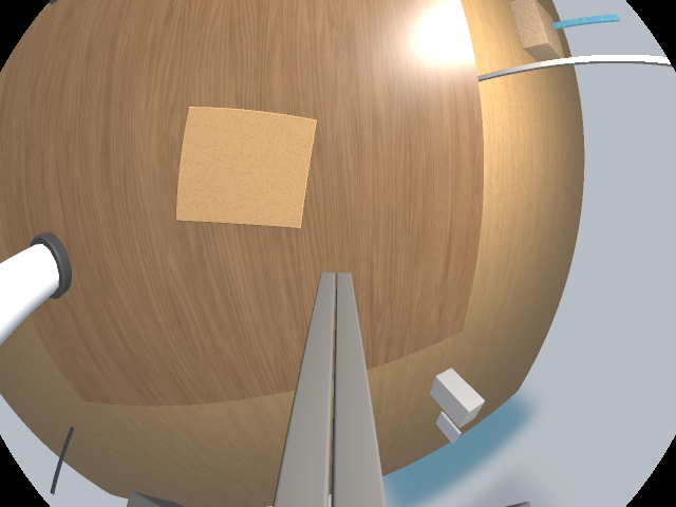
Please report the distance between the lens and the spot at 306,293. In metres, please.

0.292 meters or so.

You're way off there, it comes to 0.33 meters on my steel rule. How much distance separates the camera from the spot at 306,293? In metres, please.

Using the given value, 0.33 meters.

